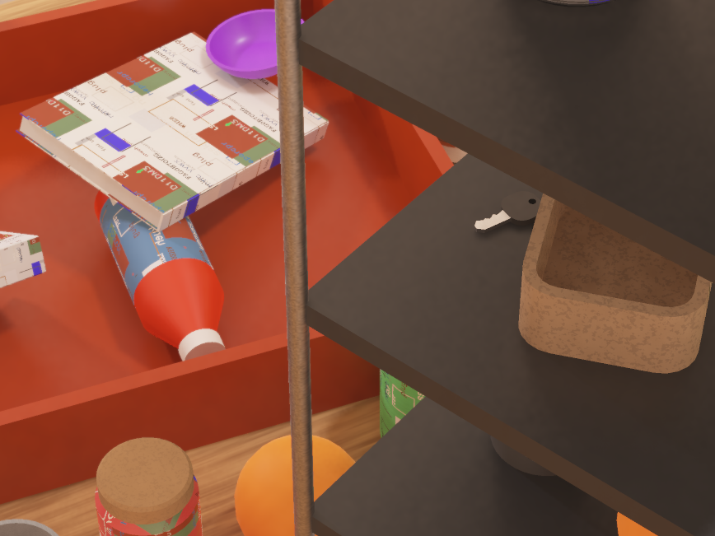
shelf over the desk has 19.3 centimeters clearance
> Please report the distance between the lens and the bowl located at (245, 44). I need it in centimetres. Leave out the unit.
162.9
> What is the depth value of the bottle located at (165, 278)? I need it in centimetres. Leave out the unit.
143
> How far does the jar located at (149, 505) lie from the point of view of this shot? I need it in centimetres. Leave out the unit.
118.2
